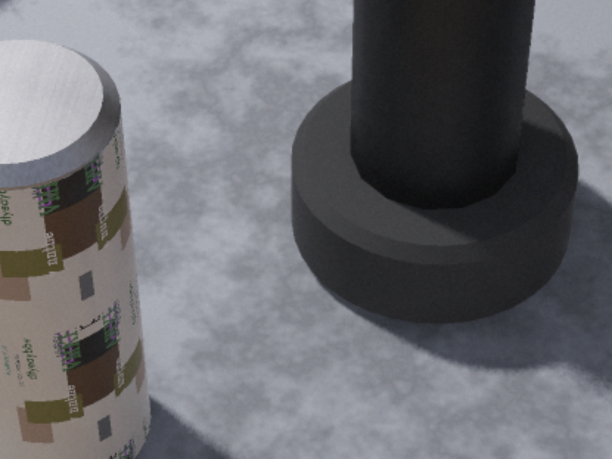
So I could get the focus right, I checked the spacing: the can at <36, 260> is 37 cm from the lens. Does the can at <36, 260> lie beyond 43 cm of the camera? No.
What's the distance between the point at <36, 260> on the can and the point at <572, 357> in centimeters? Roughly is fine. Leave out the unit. 15
